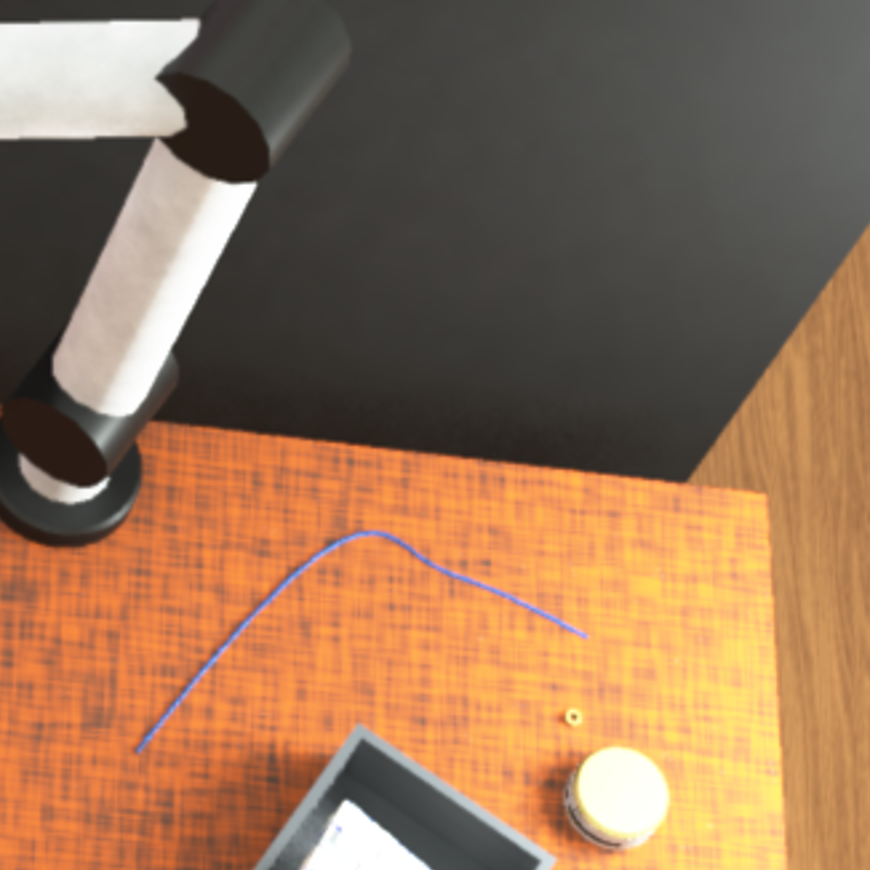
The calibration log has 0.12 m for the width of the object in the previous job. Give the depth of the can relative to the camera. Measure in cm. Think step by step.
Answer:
Real size ≈ 8.8 cm
Endpoints: (580, 833), (650, 764)
Size in the image = √((650 − 580)² + (833 − 764)²) = 98 px
Focal length ≈ 3700 px
Depth = focal length × real size / size in the image = 3700 × 8.8 / 98 = 332.2 cm
